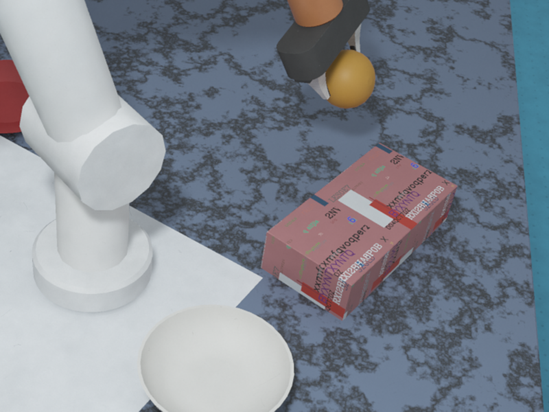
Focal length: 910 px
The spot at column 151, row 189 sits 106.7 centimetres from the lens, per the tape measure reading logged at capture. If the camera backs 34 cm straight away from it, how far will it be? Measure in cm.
140.7 cm

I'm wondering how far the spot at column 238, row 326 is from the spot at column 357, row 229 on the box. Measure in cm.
17.4 cm

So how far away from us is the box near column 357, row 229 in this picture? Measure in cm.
97.9 cm

